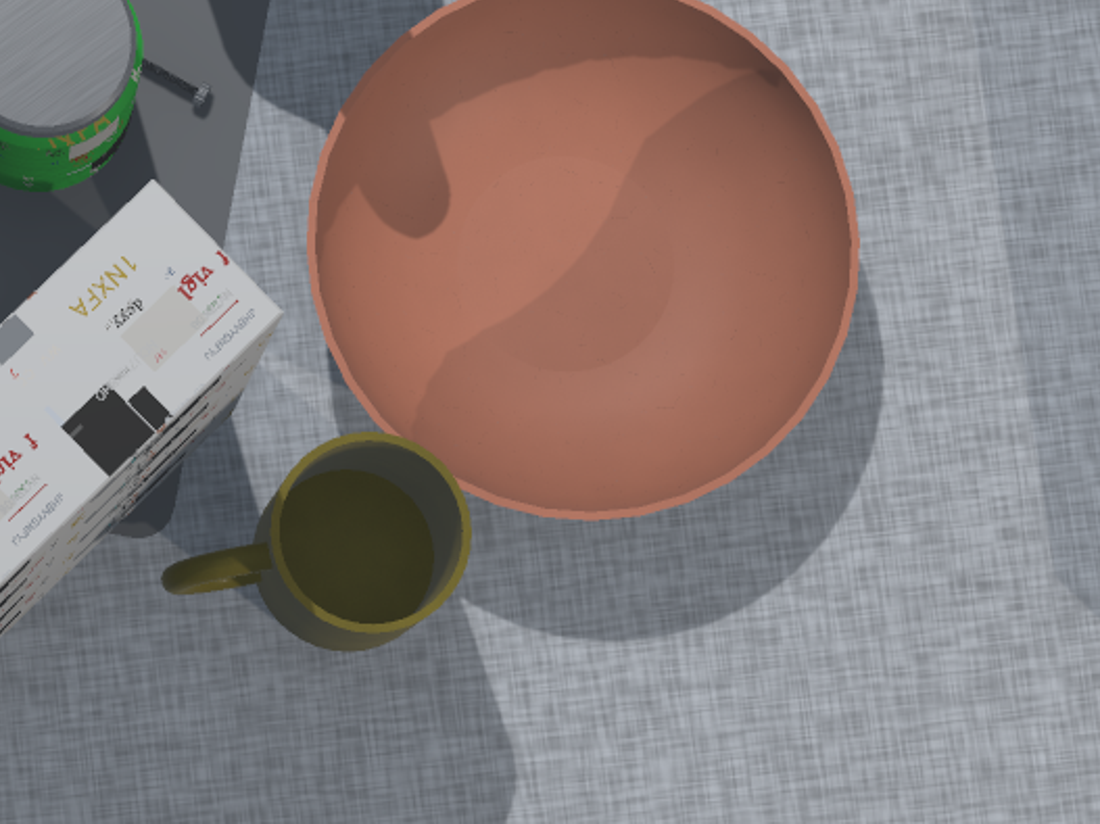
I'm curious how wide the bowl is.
0.2 m.
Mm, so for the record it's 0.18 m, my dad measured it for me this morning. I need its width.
0.18 m.
